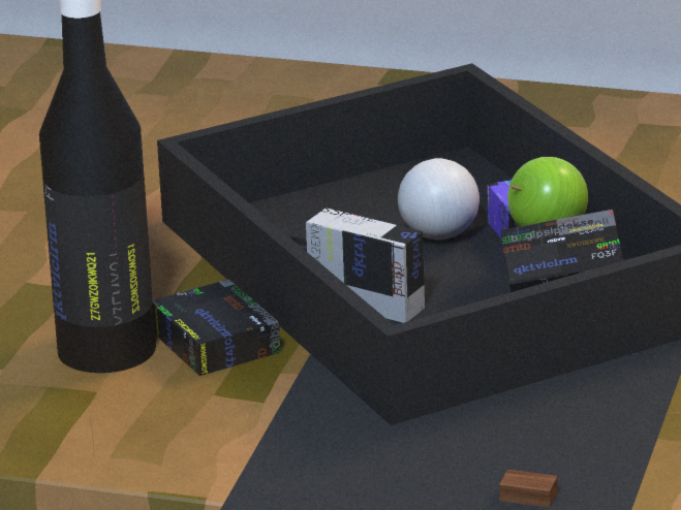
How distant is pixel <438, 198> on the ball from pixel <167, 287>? Around 0.8 ft
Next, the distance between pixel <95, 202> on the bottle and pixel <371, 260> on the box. Around 0.8 ft
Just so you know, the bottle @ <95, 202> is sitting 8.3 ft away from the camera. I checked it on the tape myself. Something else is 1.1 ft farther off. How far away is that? 9.4 ft
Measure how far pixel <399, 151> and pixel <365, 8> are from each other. Around 1 ft
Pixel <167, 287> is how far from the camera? Around 9 ft
